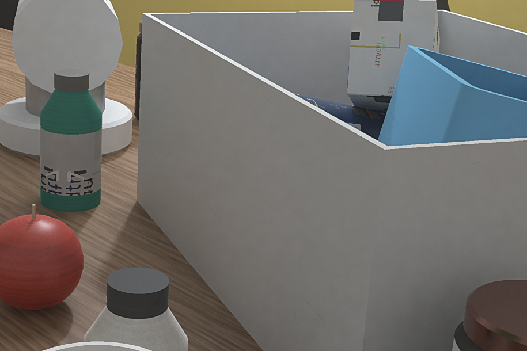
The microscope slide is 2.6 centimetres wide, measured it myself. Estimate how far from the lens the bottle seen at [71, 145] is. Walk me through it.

Physical size ≈ 5.2 cm
Opposite edges: (40, 140), (101, 140)
Size in the image = 101 - 40 = 61 px
Focal length ≈ 960 px
Distance from the camera = focal length * physical size / size in the image = 960 * 5.2 / 61 = 81.8 cm
